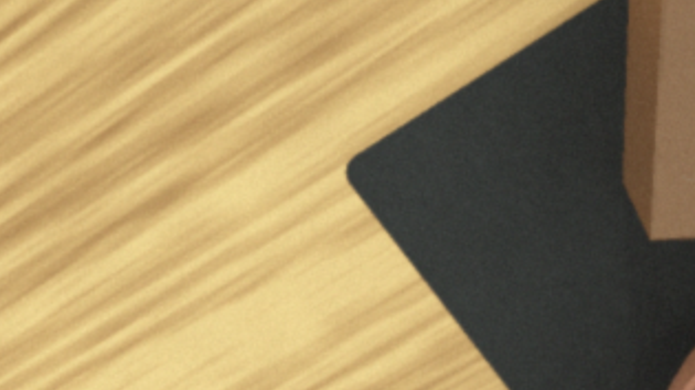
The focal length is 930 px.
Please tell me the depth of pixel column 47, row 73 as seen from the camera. approximately 33.5 cm
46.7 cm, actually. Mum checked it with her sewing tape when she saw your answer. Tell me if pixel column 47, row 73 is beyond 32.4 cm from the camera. yes
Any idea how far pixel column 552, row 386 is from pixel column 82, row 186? approximately 27.6 cm
